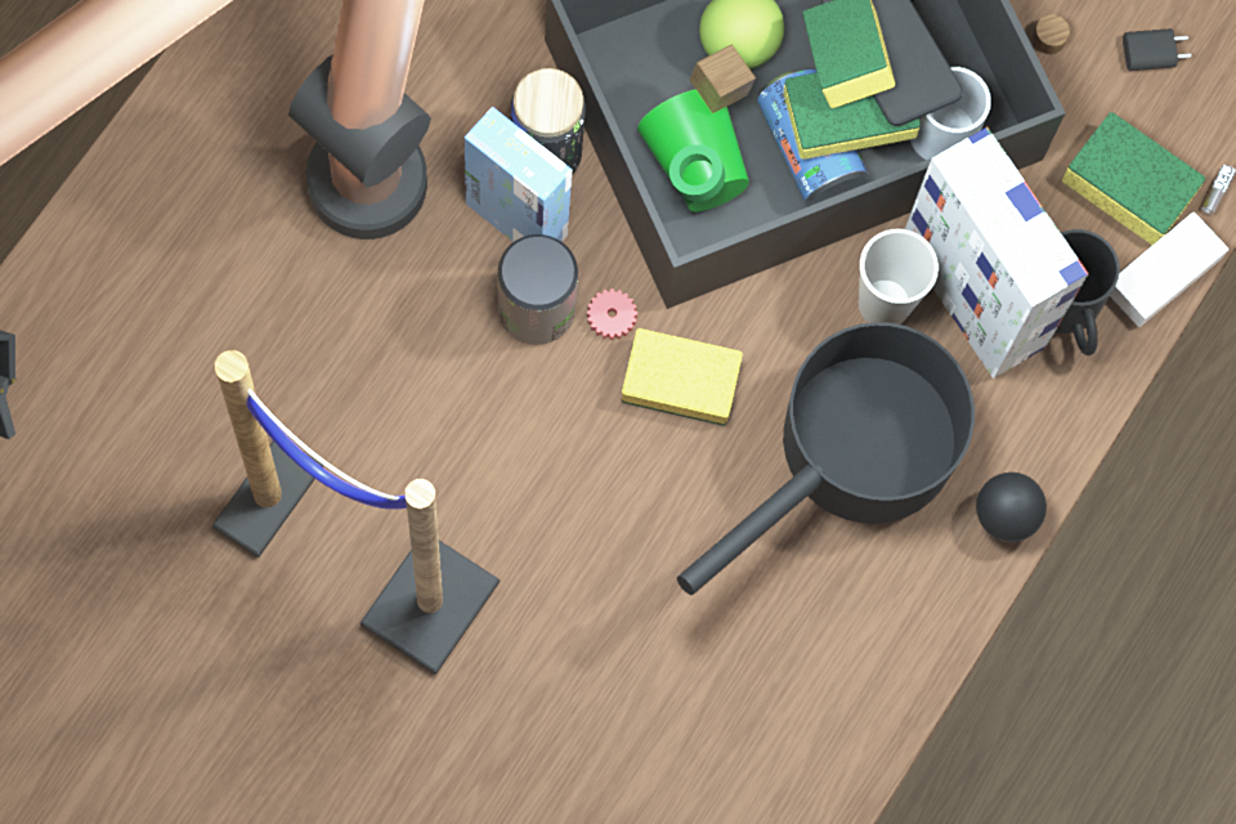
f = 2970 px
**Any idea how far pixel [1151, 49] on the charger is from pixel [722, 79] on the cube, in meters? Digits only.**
0.45

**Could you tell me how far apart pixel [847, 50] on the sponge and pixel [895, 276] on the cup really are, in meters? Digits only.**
0.22

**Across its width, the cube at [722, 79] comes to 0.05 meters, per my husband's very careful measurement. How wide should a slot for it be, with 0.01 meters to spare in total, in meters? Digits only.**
0.06

